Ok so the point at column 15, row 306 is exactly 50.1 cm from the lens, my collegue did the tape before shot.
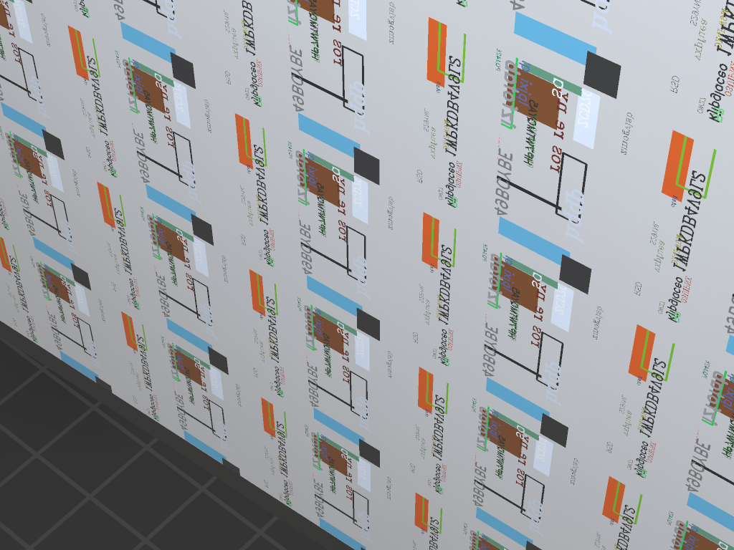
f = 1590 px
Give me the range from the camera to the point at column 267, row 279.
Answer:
The point at column 267, row 279 sits 39.3 cm from the camera.
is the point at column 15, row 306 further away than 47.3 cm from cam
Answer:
Yes.
